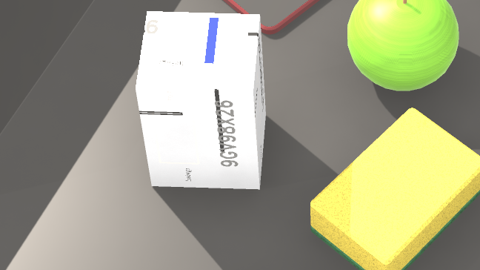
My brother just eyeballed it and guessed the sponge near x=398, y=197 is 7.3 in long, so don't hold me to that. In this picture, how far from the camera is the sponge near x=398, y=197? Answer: 39.6 in
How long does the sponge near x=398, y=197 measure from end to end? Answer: 4.3 in
